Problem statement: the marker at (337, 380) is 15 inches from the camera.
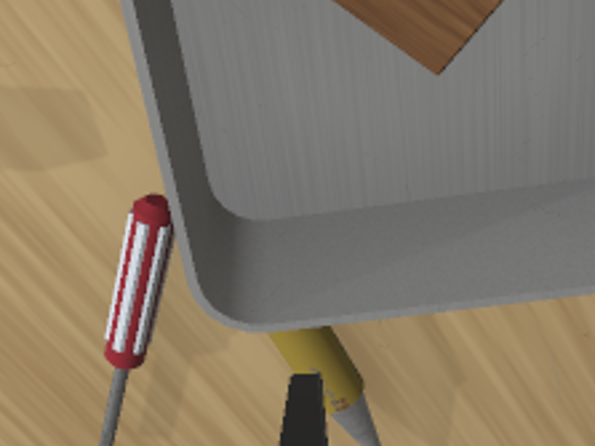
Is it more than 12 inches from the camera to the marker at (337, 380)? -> yes
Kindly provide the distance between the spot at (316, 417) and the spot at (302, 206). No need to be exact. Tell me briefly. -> I get 9 inches.
